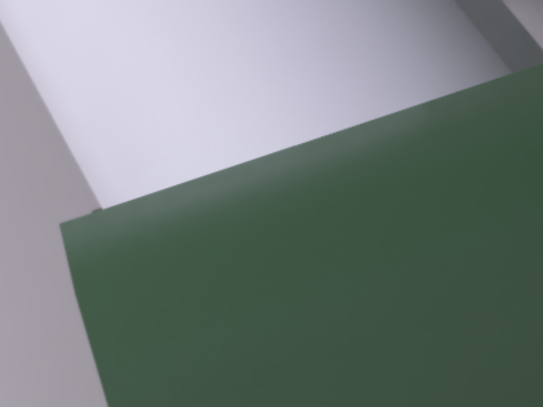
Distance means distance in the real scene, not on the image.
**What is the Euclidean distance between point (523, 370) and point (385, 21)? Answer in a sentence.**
They're about 5.7 cm apart.

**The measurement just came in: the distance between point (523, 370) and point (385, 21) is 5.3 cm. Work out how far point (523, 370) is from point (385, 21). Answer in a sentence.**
The stated value is 5.3 cm.

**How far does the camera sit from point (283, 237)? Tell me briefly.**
Depth: 16.7 cm.

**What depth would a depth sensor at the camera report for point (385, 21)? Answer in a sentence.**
It's 19.4 cm away.

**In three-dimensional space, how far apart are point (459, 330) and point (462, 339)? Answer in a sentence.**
I get 0.1 cm.

